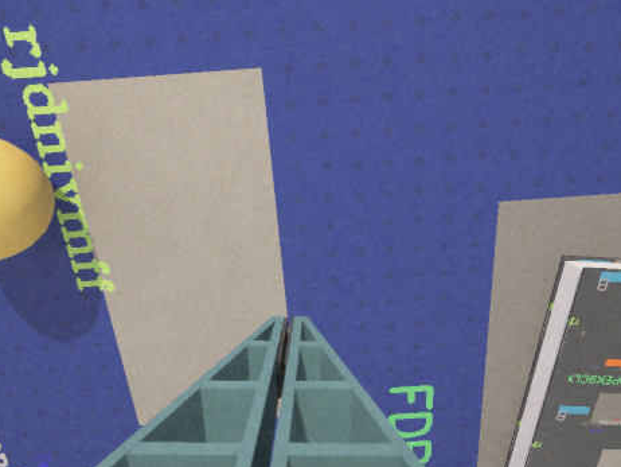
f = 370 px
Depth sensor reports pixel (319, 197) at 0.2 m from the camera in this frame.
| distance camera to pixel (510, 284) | 0.21 m |
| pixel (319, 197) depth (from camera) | 0.2 m |
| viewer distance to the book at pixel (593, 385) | 0.21 m |
